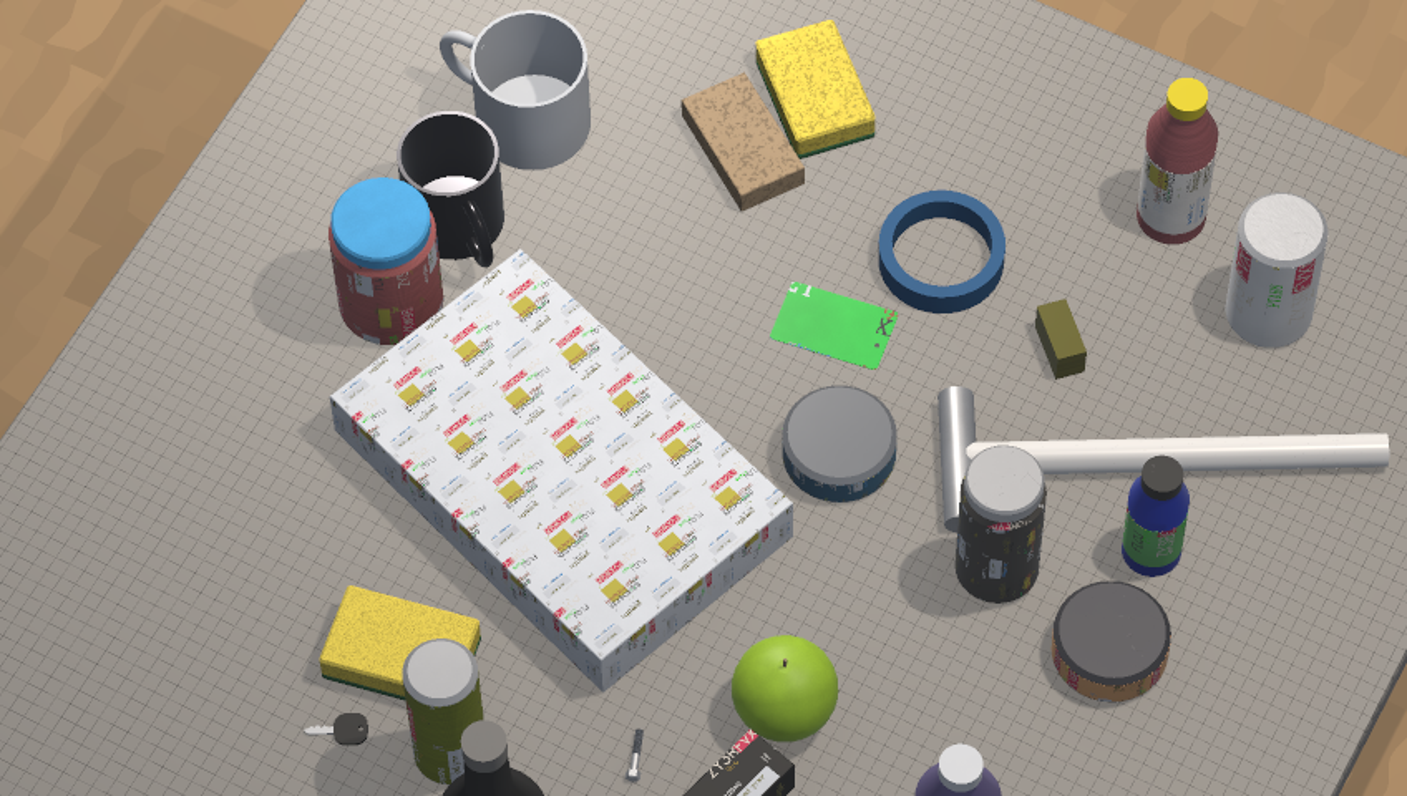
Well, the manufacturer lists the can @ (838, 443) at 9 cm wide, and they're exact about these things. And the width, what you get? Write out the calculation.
Physical size ≈ 9.0 cm (given)
There's nothing to calculate: the width is 9.0 cm.
